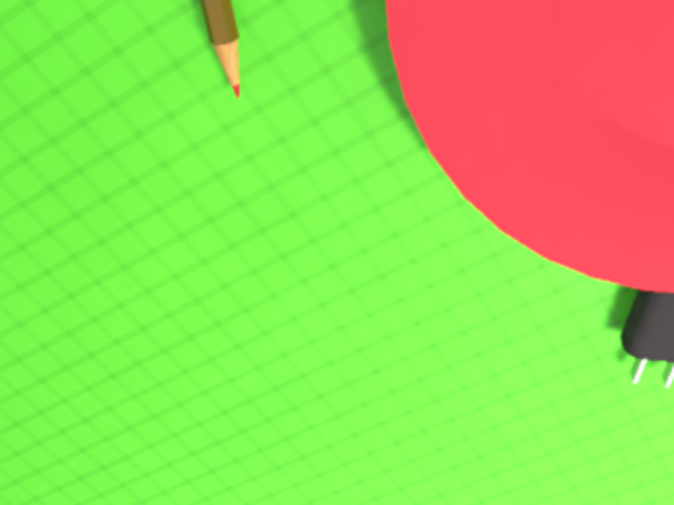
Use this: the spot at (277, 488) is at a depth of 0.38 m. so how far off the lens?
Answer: That's 0.38 m.
